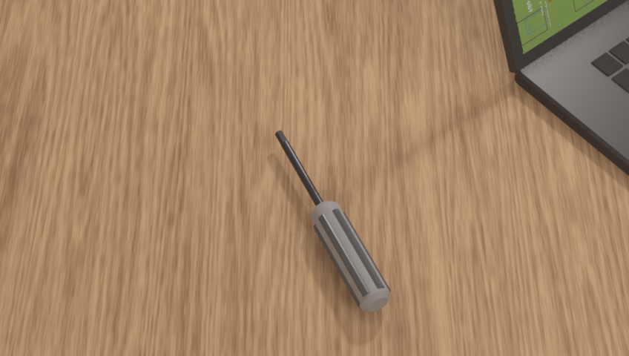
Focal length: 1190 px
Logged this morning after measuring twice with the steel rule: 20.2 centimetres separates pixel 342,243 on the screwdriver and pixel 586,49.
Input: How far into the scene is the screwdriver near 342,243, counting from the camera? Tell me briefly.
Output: 57.8 centimetres from the camera.
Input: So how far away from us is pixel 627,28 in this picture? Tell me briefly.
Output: Depth: 69 centimetres.
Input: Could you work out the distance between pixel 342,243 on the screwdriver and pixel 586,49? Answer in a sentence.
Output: It comes to 20.2 centimetres.
